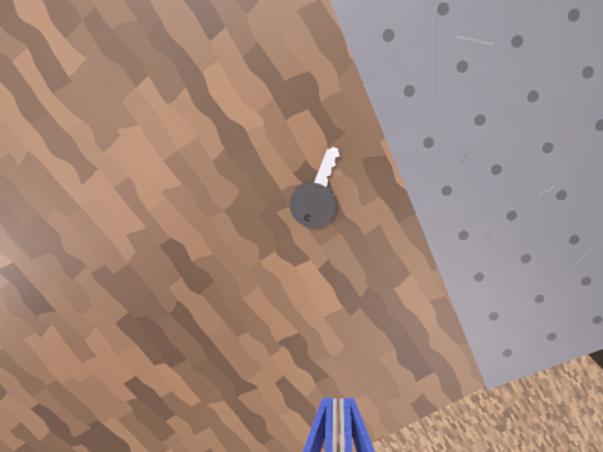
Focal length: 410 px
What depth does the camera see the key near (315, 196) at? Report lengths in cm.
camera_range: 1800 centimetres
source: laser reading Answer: Roughly 21.6 centimetres. The 1800 centimetres figure must have the wrong number or unit.
